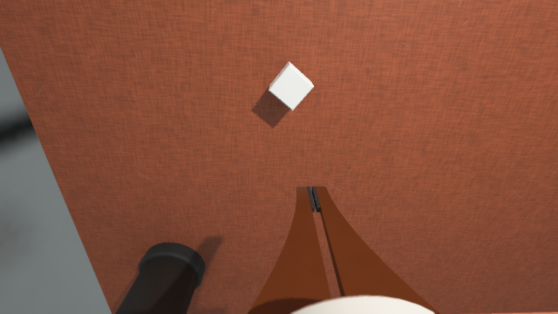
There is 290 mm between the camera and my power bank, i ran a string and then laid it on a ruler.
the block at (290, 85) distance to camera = 223 mm.
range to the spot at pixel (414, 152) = 283 mm.
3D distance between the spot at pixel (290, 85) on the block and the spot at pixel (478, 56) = 184 mm.
